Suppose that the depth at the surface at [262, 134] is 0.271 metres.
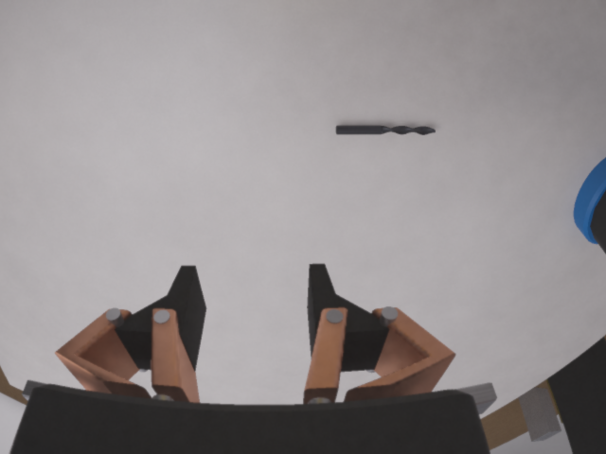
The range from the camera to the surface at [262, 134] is 0.271 metres.
